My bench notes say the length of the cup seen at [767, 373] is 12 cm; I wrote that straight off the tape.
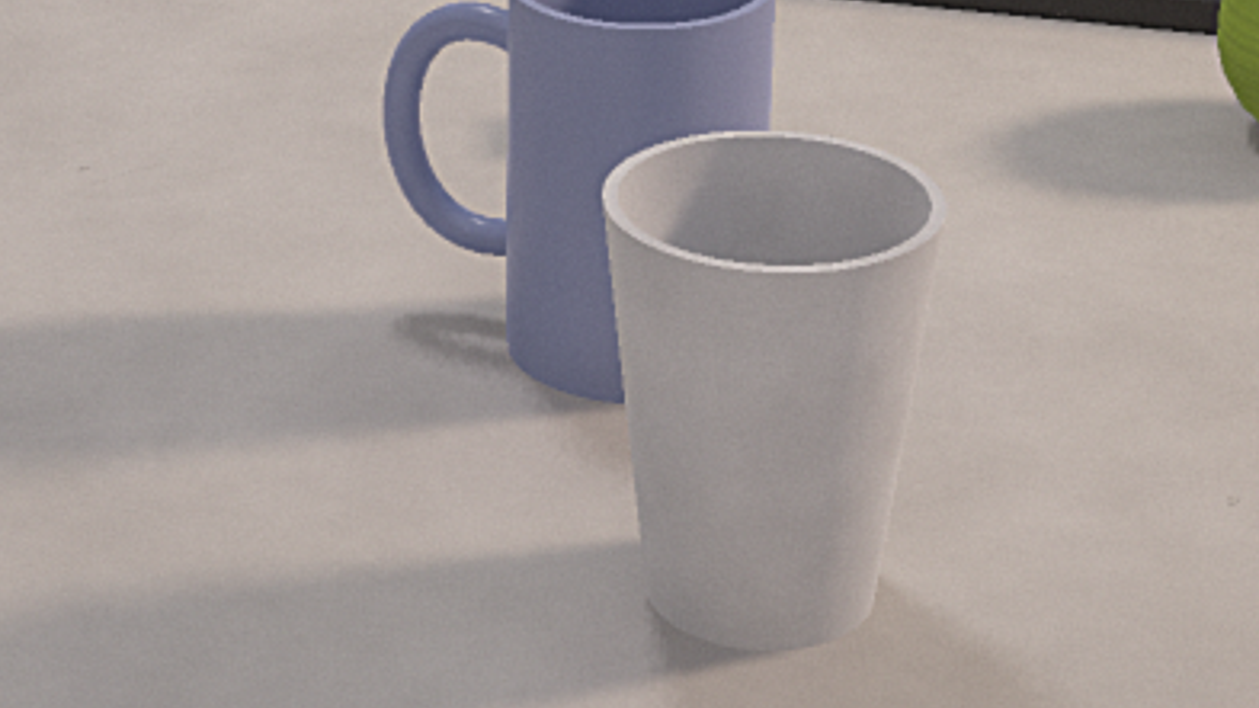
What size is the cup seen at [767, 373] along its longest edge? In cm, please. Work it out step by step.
Real size = 12.0 cm (from the question)
Answer: 12.0 cm
